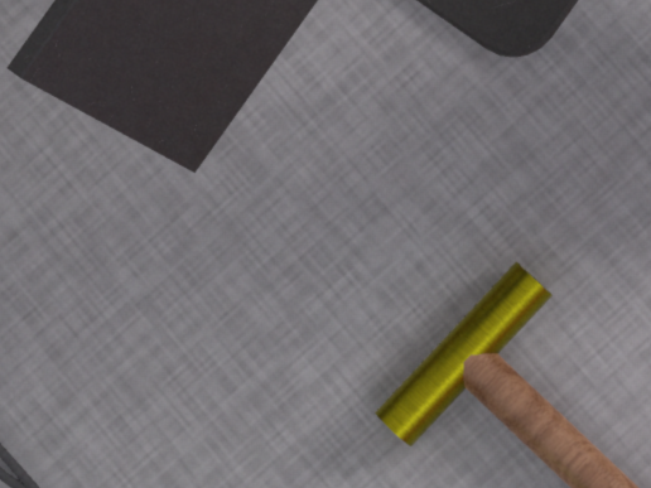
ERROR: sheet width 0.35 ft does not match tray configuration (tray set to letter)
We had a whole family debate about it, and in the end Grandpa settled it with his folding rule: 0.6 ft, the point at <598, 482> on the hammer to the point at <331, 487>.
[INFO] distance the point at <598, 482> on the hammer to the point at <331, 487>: 0.6 ft
